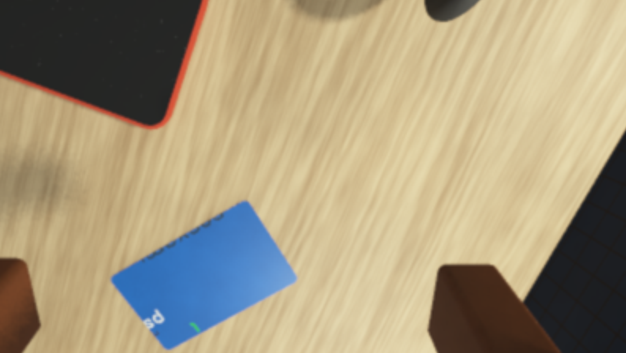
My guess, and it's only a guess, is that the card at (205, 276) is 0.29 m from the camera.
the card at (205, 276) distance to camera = 0.262 m
